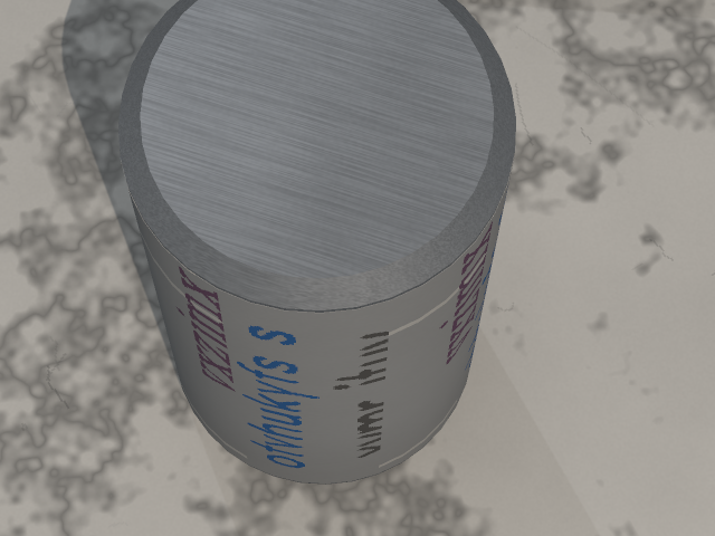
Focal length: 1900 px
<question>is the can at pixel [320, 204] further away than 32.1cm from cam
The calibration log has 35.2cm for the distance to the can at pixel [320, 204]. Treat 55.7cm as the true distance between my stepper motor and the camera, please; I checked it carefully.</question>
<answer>Yes.</answer>
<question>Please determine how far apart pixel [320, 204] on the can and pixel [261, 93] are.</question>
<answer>2.5cm</answer>
